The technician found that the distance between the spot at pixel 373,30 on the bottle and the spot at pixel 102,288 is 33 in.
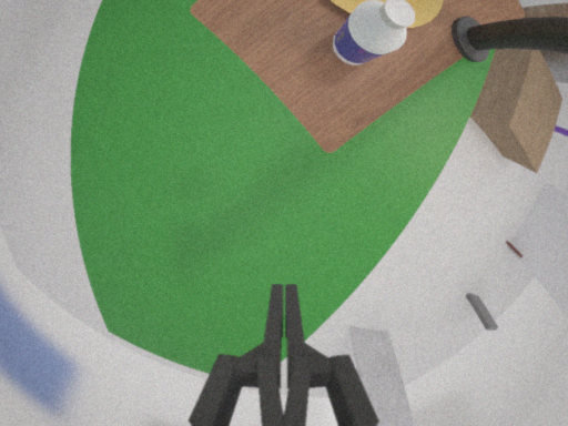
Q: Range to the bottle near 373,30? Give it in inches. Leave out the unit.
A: 5
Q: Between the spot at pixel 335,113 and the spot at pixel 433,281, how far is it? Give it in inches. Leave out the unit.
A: 74
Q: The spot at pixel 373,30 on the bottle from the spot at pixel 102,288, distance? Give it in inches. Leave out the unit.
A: 33
